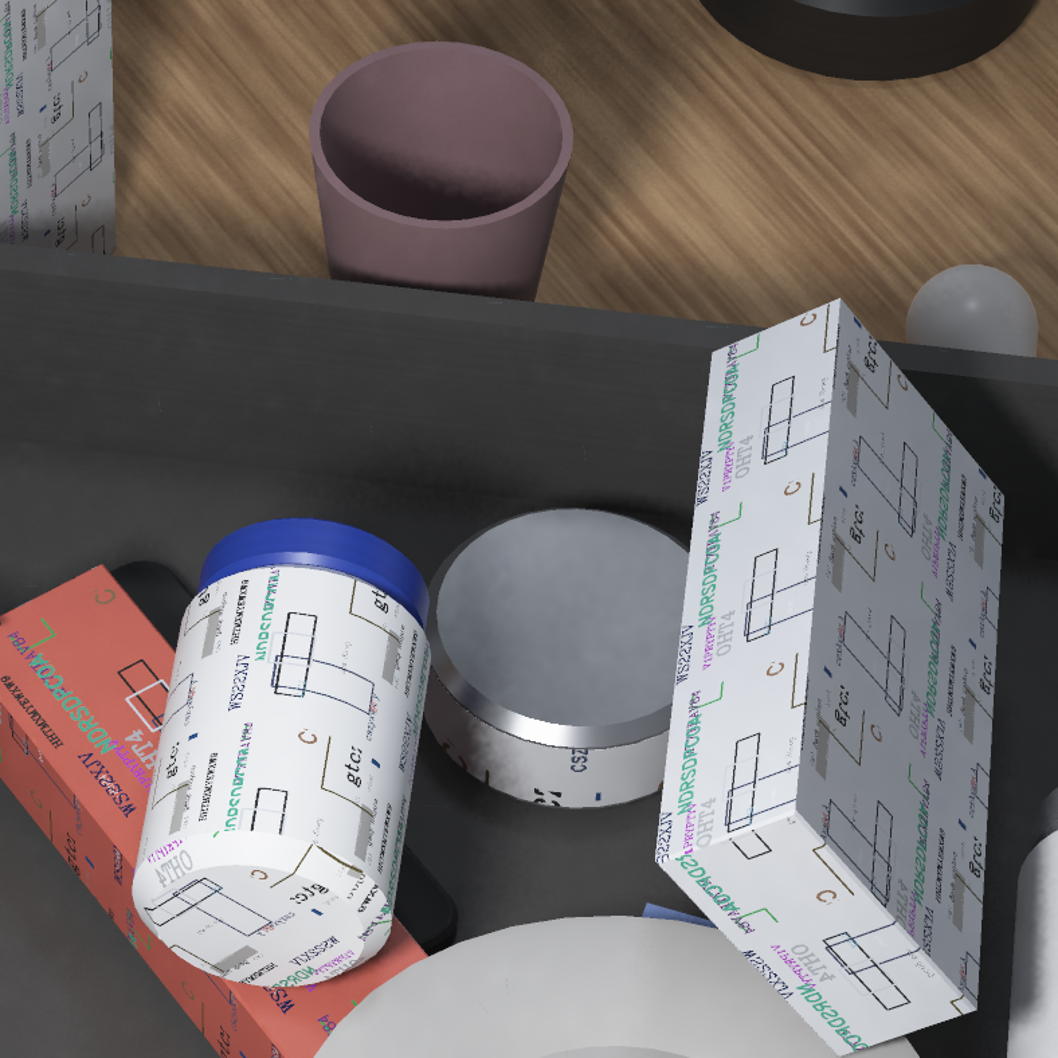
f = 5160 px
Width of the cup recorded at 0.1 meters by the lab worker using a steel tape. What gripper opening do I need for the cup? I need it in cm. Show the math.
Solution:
Real span ≈ 10.0 cm, as given
Answer: 10.0 cm
